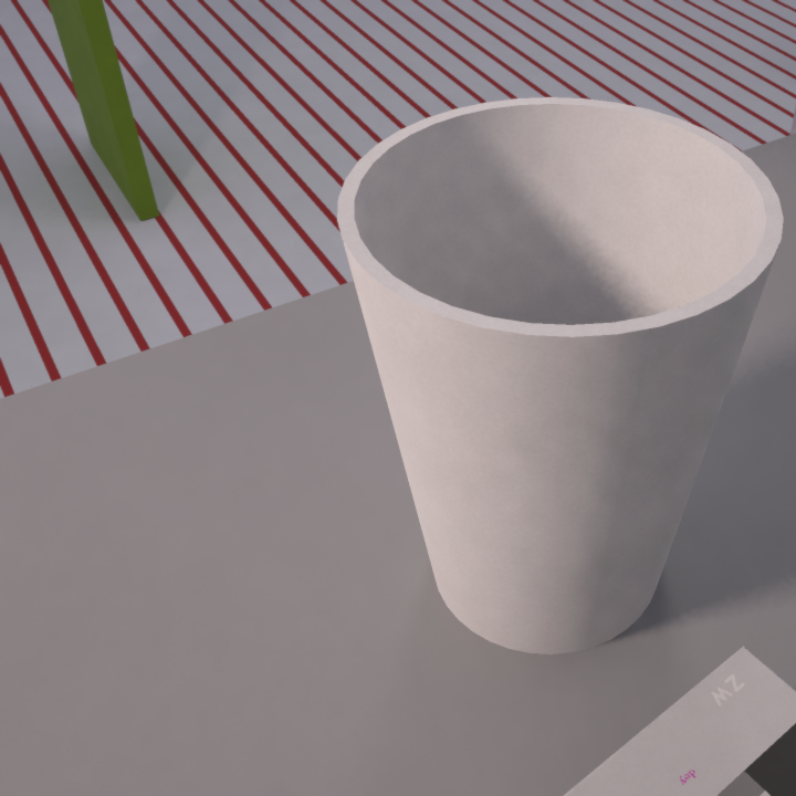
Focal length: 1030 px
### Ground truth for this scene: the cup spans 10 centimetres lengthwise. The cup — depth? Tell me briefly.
It's 16 centimetres away.

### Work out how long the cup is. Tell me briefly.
10 centimetres end to end.

